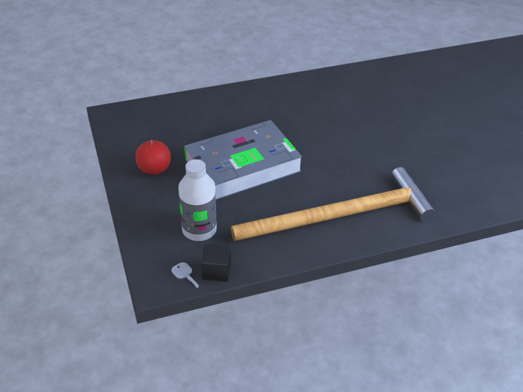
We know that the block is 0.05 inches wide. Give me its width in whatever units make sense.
It looks closer to 1.7 inches, so I'd double-check that 0.05 inches.

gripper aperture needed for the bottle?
2.1 inches

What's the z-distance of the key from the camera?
41.3 inches

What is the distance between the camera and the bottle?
41.1 inches

